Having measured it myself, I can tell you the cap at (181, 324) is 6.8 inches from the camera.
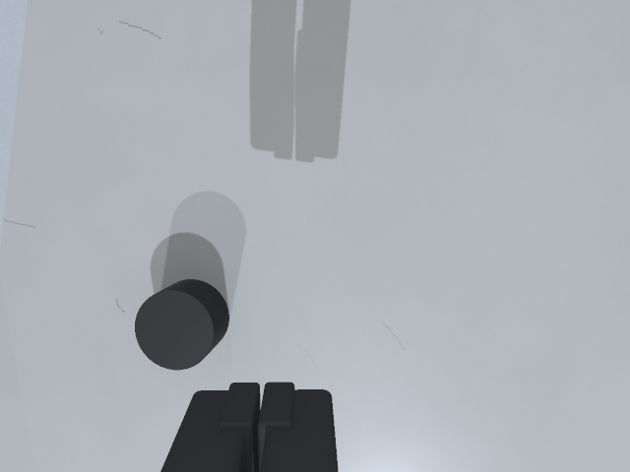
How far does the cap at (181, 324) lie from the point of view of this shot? 6.8 inches
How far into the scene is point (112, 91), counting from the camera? 7.3 inches
